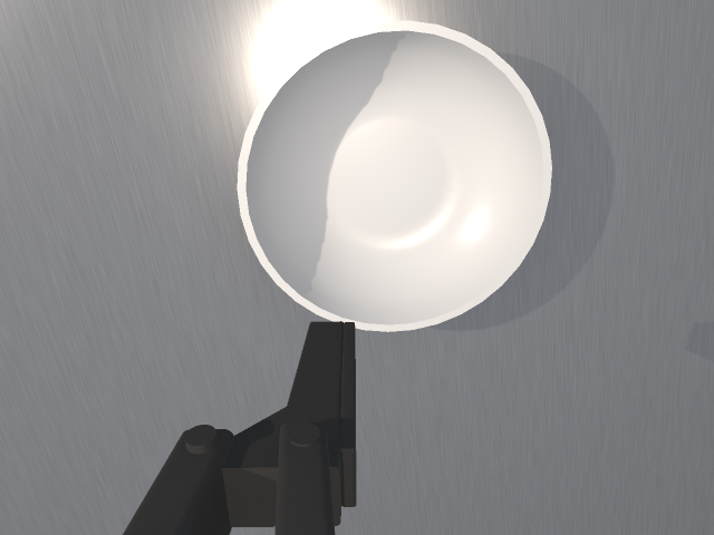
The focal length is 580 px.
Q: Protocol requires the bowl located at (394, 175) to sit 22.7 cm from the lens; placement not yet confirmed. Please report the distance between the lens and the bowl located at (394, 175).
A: Around 22.5 cm.
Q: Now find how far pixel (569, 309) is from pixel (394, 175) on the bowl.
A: Around 10.3 cm, point to point.
